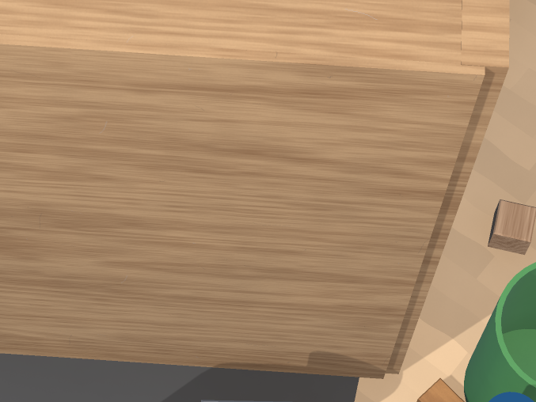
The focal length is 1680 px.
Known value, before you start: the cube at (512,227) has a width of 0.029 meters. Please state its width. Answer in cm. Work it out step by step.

Real span: about 2.9 cm, as given
Answer: 2.9 cm
